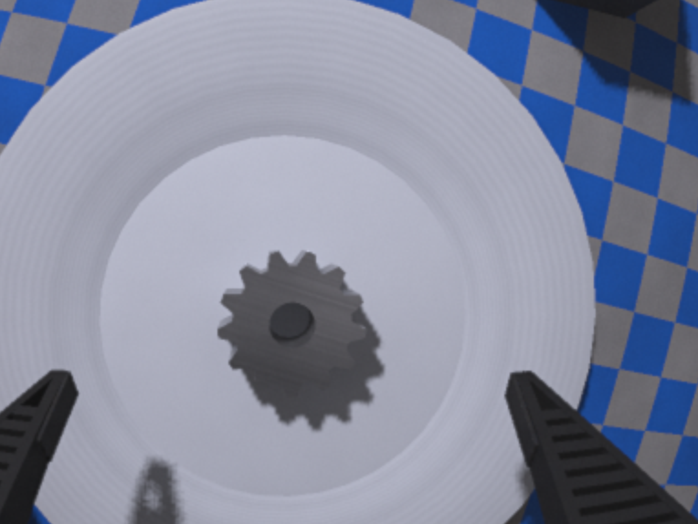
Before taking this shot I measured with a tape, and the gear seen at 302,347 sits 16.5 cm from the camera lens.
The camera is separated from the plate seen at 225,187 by 17.6 cm.
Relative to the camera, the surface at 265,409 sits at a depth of 18.1 cm.
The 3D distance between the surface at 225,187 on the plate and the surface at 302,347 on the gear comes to 5.4 cm.
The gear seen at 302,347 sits 16.5 cm from the camera.
